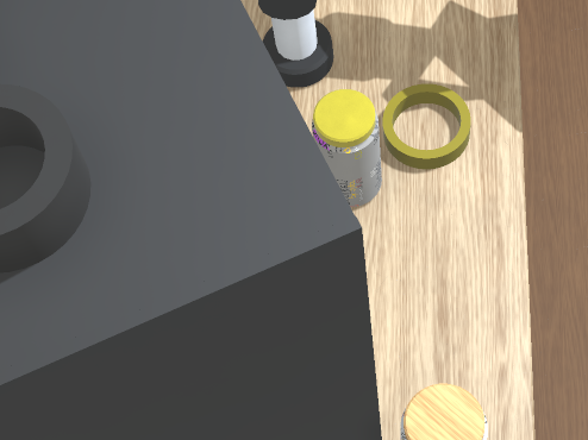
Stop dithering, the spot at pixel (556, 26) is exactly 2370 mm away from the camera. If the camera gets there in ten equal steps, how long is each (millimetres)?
237 mm
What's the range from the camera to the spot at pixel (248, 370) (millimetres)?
about 930 mm
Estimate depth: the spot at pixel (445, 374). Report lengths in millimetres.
about 1329 mm
